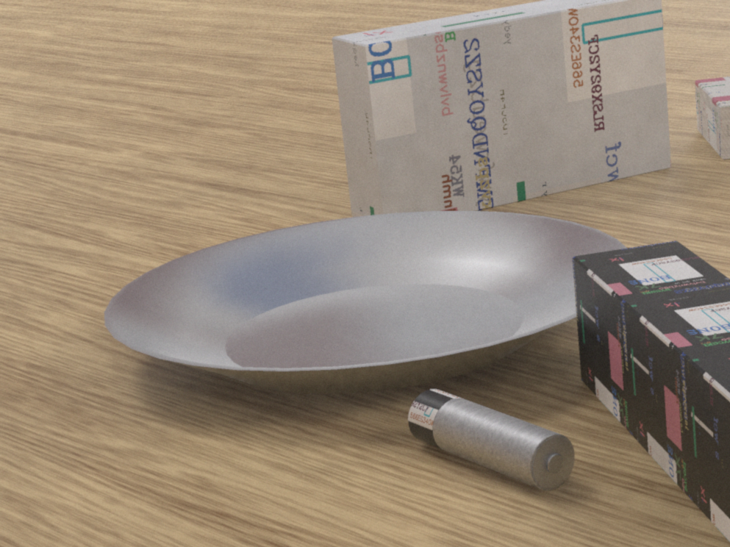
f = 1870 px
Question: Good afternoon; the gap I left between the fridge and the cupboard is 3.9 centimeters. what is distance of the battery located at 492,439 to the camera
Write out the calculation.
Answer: Physical size ~ 1.8 cm
Edge pixels: (481, 464), (501, 413)
Size in pixels = sqrt((501 - 481)**2 + (464 - 413)**2) = 55 px
Distance from the camera = focal length * physical size / size in pixels = 1870 * 1.8 / 55 = 61.2 cm
